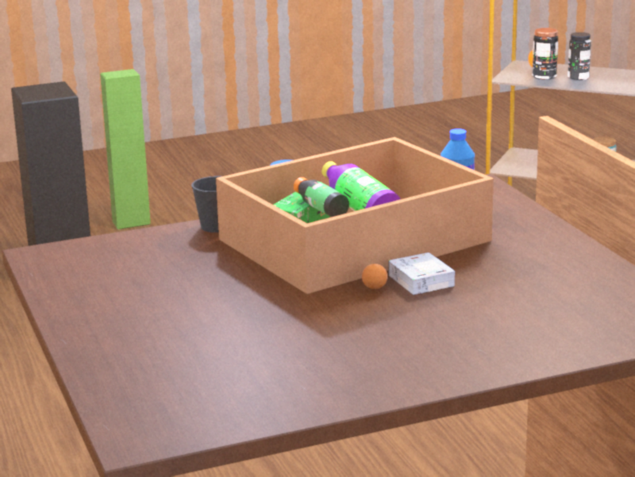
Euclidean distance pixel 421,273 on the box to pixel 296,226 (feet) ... 0.7
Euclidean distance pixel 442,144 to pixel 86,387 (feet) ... 12.9
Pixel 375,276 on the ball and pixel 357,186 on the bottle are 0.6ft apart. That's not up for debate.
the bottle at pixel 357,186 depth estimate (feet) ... 7.6
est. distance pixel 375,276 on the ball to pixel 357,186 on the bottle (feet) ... 0.6
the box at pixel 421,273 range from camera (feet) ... 7.3
